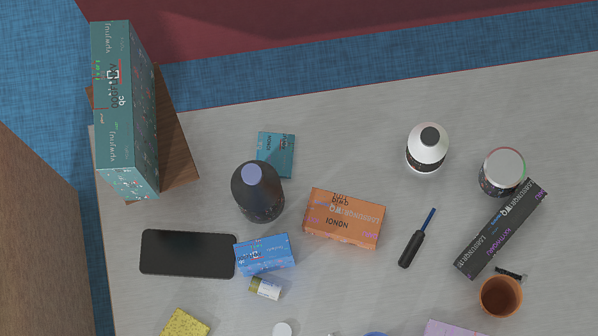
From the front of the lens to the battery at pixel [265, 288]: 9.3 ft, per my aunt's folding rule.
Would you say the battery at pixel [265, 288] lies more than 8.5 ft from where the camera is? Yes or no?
yes
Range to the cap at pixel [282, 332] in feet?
approx. 9.3 ft
